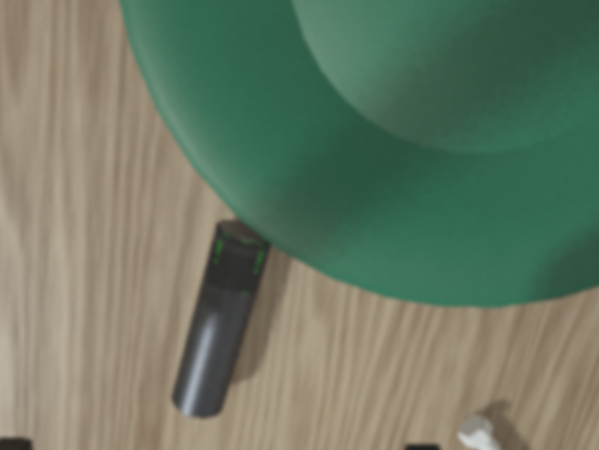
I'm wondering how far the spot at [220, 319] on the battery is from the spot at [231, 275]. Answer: Roughly 12 mm
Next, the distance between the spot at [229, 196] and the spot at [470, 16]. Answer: Roughly 66 mm
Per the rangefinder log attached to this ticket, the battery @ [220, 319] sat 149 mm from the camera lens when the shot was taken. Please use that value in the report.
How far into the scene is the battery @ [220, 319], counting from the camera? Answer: 149 mm
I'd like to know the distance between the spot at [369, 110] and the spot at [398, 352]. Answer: Roughly 66 mm
